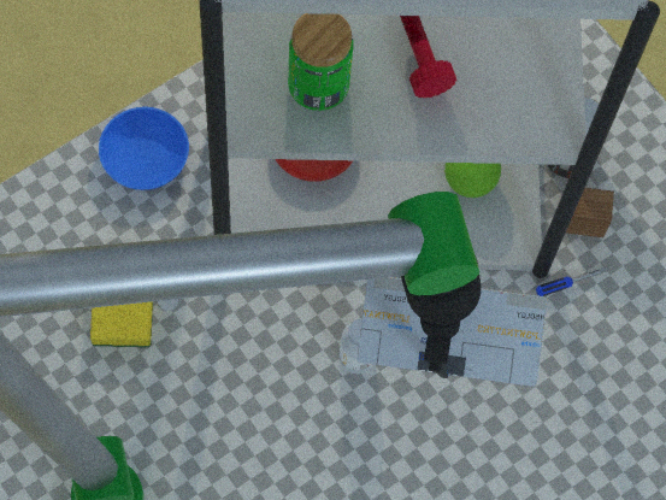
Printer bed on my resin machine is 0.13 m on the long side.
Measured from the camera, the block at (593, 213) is 2.2 m away.
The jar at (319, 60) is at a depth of 1.8 m.
